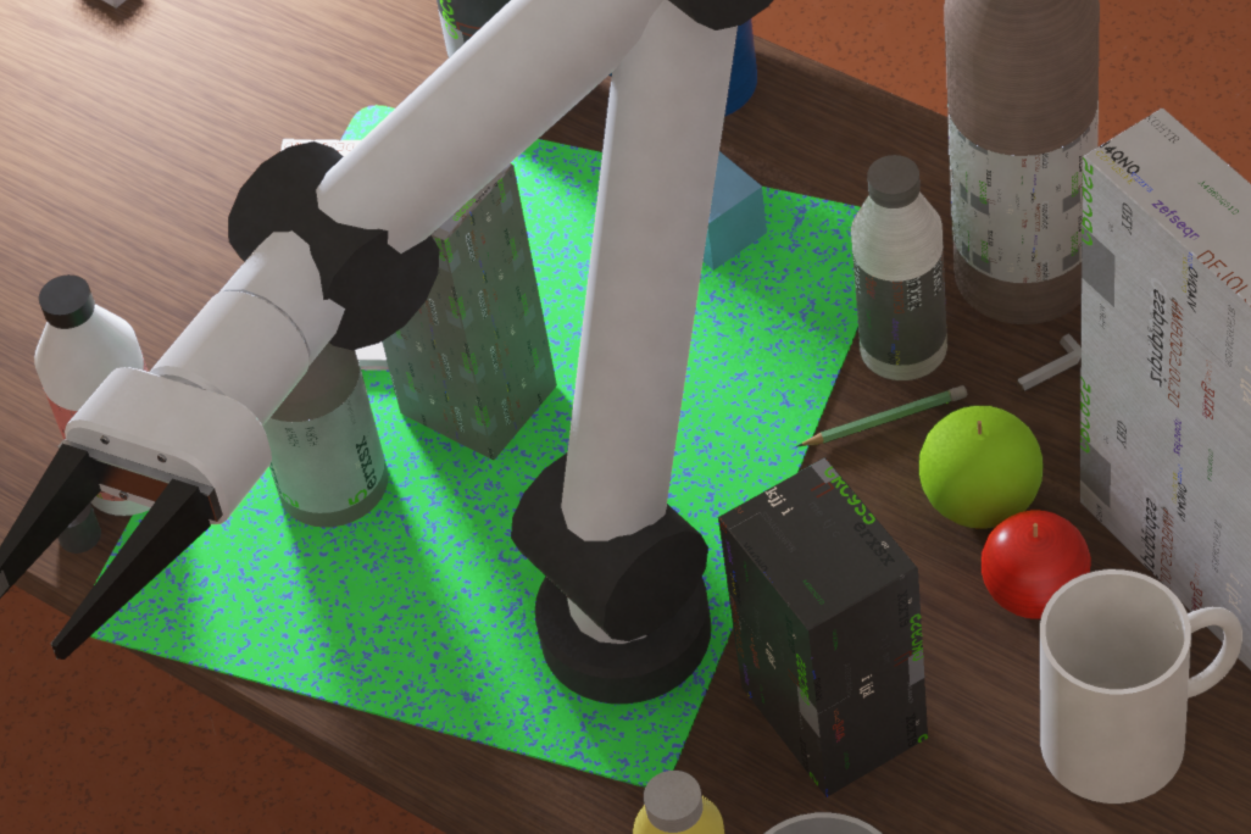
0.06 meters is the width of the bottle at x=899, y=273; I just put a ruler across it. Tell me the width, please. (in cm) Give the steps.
Real span = 6.0 cm, as given
There's nothing to calculate: the width is 6.0 cm.
